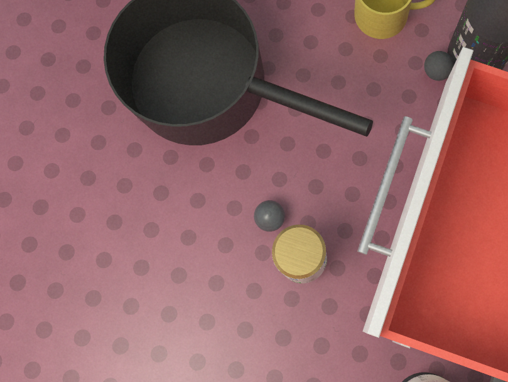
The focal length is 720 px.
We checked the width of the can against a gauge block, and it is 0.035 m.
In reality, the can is 0.035 m wide.
